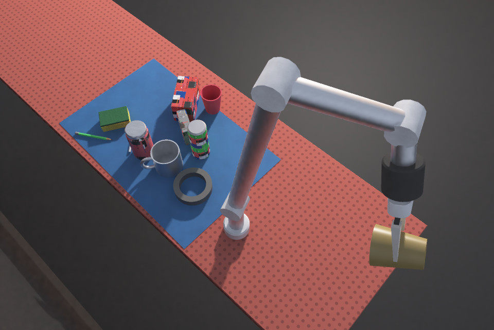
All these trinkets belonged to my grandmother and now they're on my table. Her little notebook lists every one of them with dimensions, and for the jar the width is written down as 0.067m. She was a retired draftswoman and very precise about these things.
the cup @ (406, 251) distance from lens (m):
0.896
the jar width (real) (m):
0.067
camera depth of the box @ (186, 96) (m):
1.441
